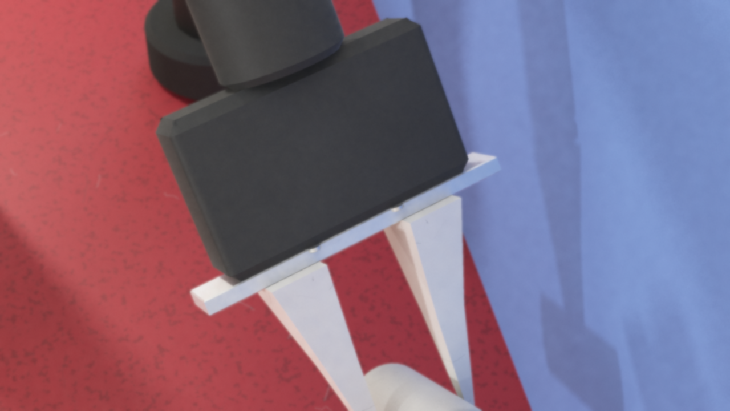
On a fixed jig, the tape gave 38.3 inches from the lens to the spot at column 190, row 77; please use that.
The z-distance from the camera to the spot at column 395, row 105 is 22.2 inches.
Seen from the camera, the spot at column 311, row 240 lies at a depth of 22 inches.
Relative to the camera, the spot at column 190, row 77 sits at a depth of 38.3 inches.
